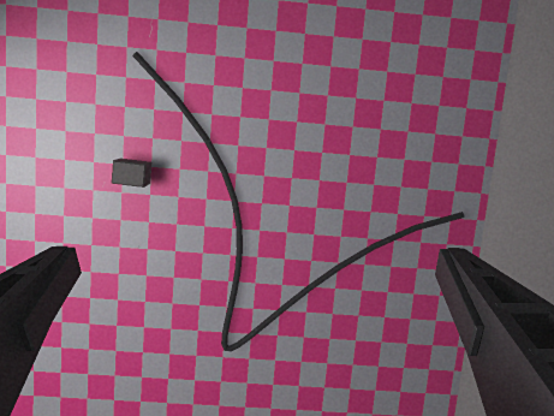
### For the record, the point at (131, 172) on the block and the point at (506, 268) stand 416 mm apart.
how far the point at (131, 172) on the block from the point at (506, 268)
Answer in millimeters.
416 mm.

